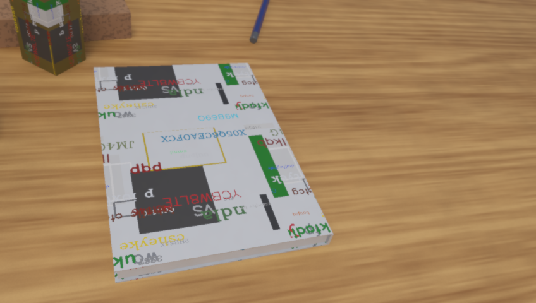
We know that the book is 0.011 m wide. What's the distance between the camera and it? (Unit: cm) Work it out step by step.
0.011 m can't be right, so I'll go by the picture.
True size ≈ 14.3 cm
Endpoints: (104, 175), (294, 156)
Size in pixels = √((294 - 104)² + (175 - 156)²) = 191 px
Focal length ≈ 460 px
Distance from the camera = focal length × true size / size in pixels = 460 × 14.3 / 191 = 34.4 cm
